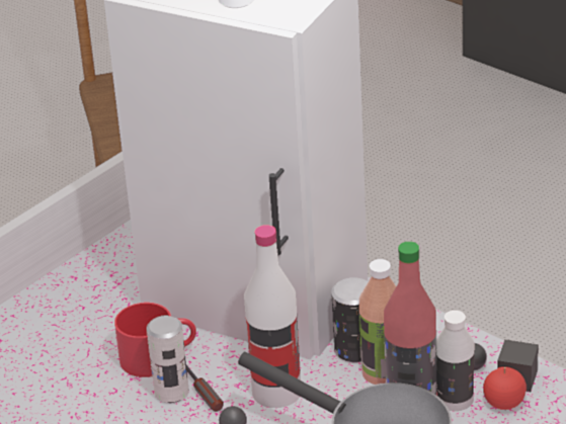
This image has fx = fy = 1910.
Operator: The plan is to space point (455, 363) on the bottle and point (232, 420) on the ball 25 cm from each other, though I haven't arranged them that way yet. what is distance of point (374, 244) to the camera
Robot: The camera is 459 cm from point (374, 244).
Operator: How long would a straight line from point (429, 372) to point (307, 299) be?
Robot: About 23 cm, straight-line.
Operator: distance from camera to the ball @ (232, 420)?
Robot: 281 cm or so.
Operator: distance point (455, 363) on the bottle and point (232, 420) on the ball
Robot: Just about 34 cm.
